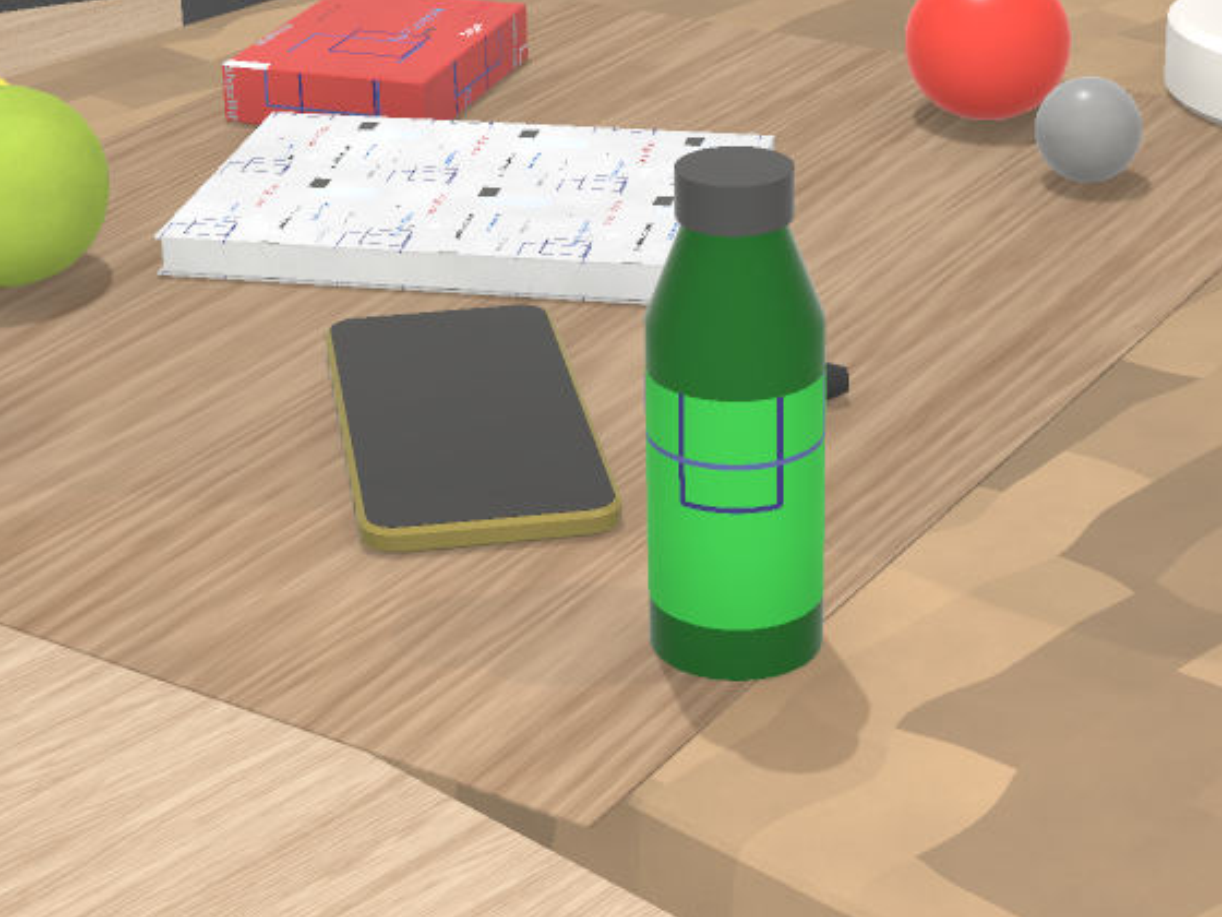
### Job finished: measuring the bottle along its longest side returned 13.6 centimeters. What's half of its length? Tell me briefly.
That comes to 6.8 centimeters.

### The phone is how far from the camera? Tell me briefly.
83.7 centimeters.

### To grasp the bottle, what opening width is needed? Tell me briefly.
4.4 centimeters wide.

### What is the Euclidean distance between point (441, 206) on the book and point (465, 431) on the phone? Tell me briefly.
It comes to 17.3 centimeters.

